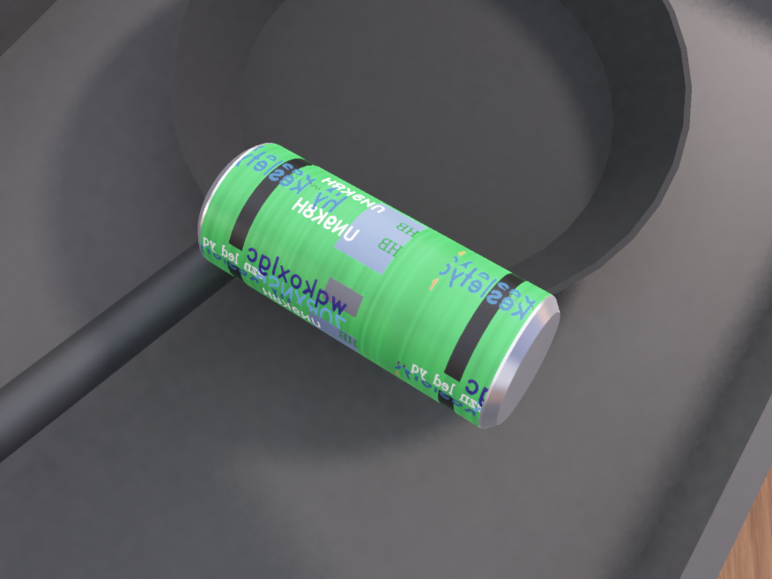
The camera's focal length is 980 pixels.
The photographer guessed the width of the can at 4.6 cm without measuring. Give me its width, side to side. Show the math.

Distance ≈ 35.5 cm
Edges: (337, 340), (411, 217)
Size in pixels = sqrt((411 - 337)^2 + (340 - 217)^2) = 144 px
Physical size = distance * size in pixels / focal length = 35.5 * 144 / 980 = 5.2 cm
